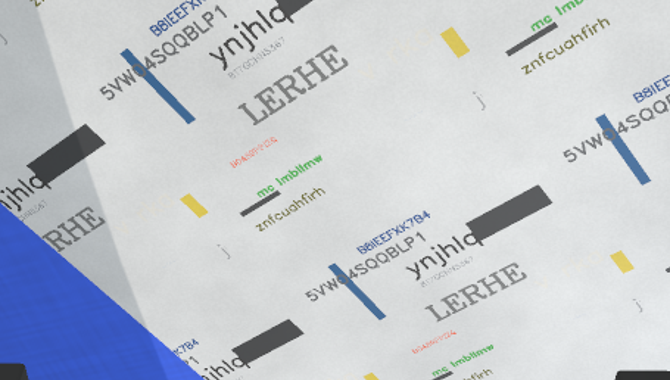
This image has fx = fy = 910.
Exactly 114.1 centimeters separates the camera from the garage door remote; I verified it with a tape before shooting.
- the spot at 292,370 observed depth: 31.4 centimeters
